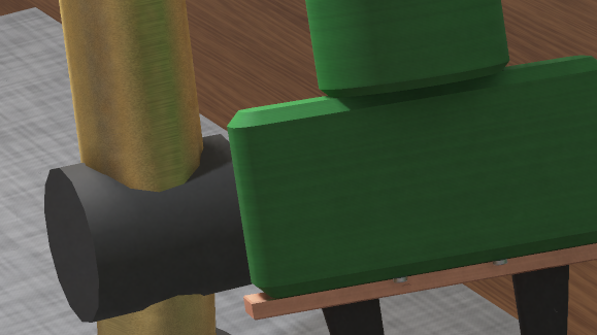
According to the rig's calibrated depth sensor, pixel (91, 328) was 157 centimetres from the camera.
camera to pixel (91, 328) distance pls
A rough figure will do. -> 157 centimetres.
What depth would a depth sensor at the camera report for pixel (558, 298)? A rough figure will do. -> About 103 centimetres.
